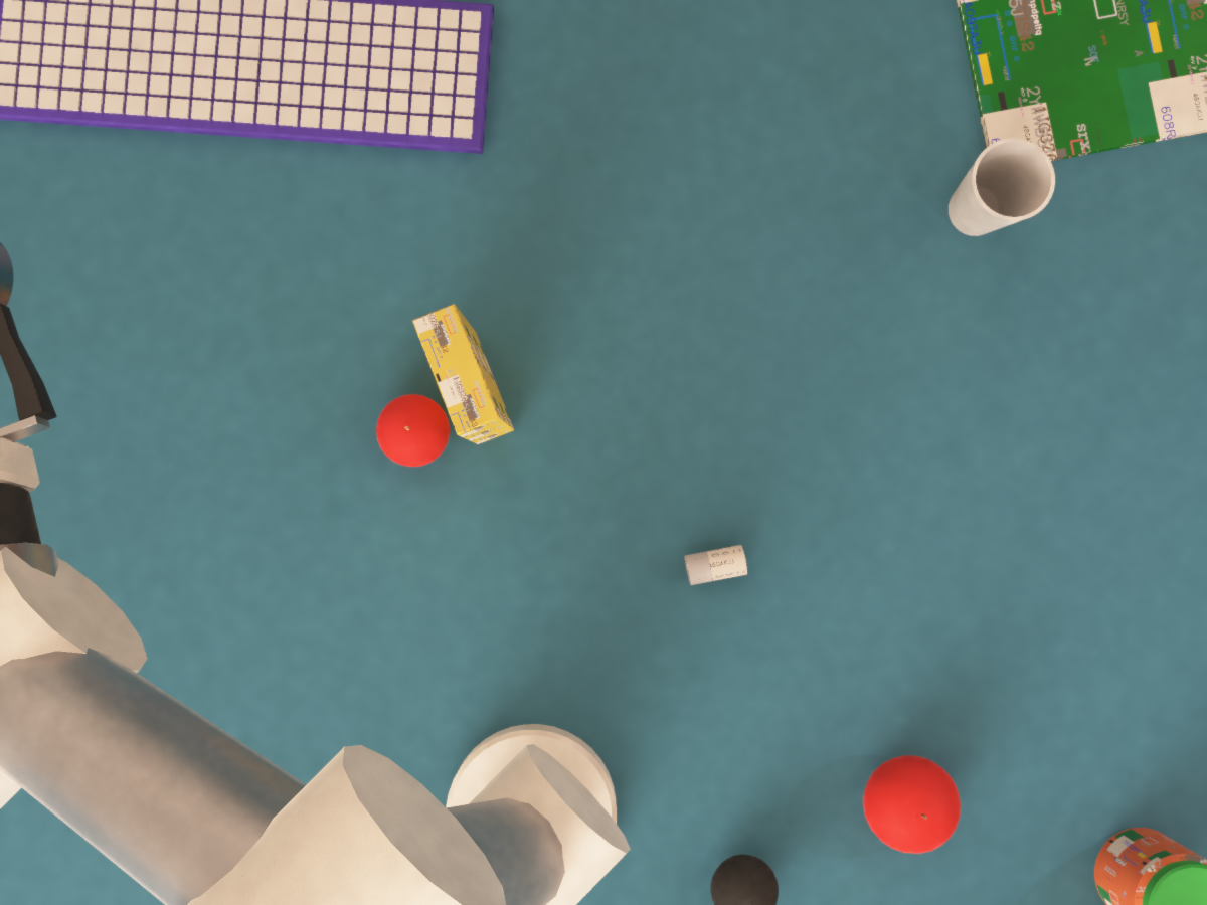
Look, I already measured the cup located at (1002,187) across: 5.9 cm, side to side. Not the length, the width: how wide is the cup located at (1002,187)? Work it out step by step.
Real size = 5.9 cm (your figure)
So the width is 5.9 cm.
